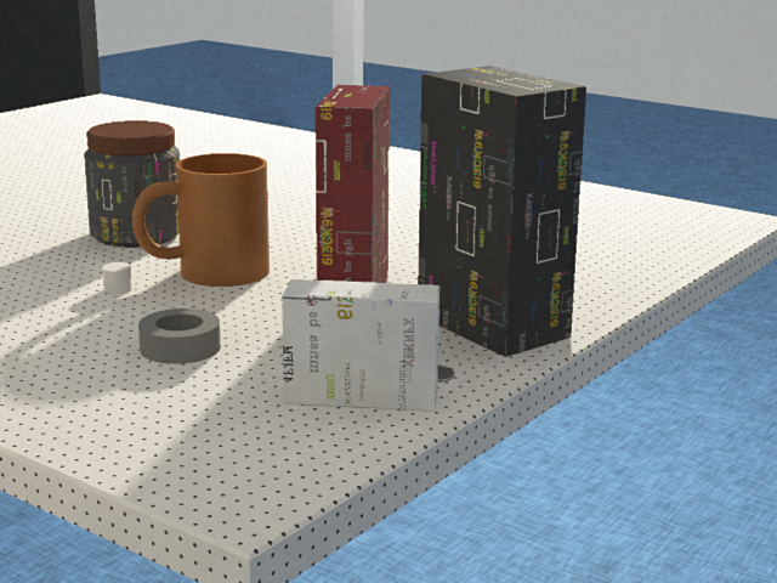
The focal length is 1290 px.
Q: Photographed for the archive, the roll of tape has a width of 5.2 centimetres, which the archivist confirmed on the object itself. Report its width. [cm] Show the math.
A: True size = 5.2 cm (your figure)
There's nothing to calculate: the width is 5.2 cm.
